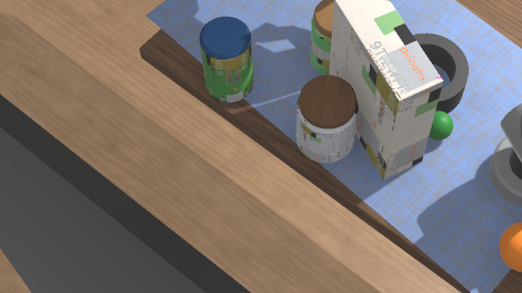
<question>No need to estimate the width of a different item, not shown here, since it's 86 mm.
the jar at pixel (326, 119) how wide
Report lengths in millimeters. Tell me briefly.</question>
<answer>Looks like 75 mm.</answer>
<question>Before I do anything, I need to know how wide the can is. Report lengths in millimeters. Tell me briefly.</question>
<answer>Maybe 63 mm.</answer>
